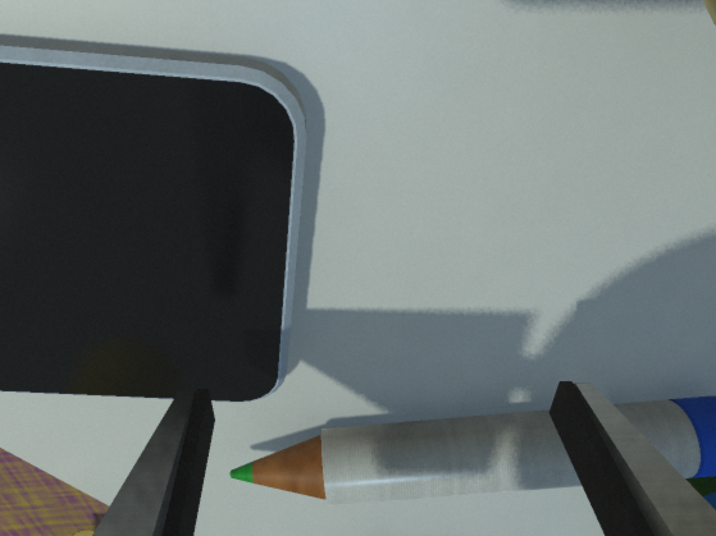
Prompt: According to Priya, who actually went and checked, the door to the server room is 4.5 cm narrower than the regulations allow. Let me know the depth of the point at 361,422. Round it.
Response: 14 cm

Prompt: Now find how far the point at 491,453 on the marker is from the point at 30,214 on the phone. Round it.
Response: 11 cm

